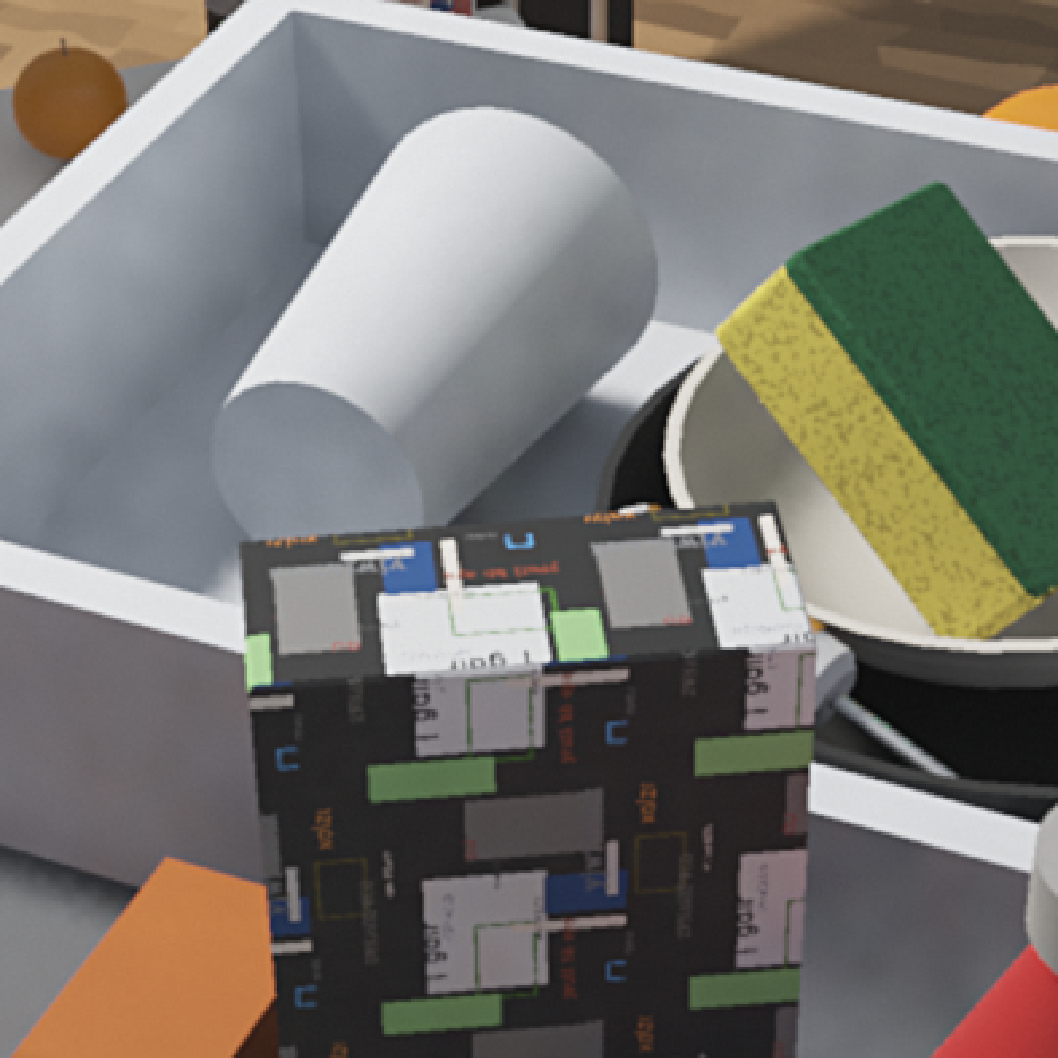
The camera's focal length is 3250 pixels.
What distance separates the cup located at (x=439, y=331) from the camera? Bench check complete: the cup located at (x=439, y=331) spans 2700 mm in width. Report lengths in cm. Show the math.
2700 mm can't be right, so I'll go by the picture.
True size: about 6.7 cm
Edges: (328, 250), (526, 448)
Apparent size = sqrt((526 - 328)^2 + (448 - 250)^2) = 280 px
Depth = focal length * true size / apparent size = 3250 * 6.7 / 280 = 77.8 cm
